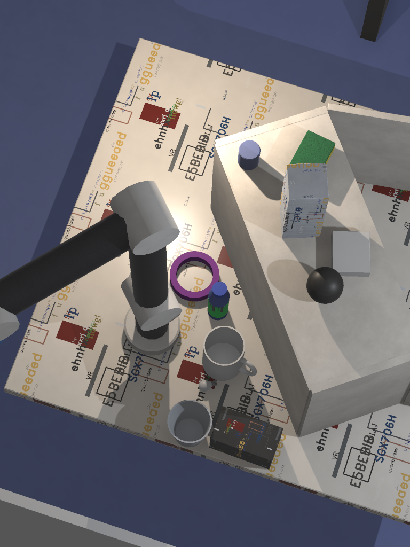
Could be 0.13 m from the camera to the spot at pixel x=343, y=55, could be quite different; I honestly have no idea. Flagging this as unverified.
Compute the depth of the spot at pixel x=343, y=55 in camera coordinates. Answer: 4.29 m
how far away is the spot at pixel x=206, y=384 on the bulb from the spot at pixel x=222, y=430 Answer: 0.12 m
